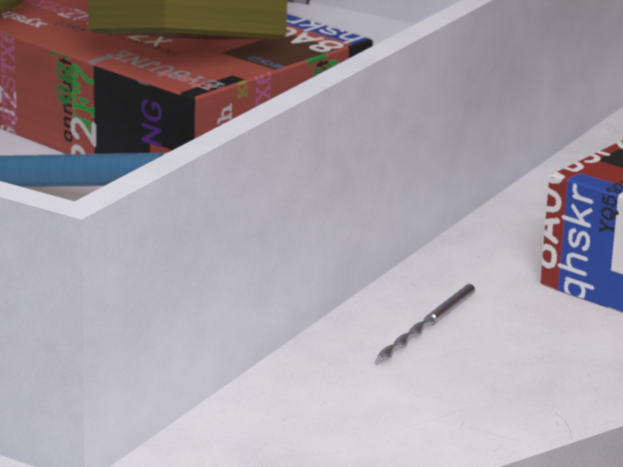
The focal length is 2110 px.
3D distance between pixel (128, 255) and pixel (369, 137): 13 cm
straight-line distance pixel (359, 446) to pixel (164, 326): 6 cm
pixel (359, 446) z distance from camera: 57 cm
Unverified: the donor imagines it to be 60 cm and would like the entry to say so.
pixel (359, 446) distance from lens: 57 cm
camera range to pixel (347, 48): 76 cm
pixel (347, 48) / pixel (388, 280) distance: 12 cm
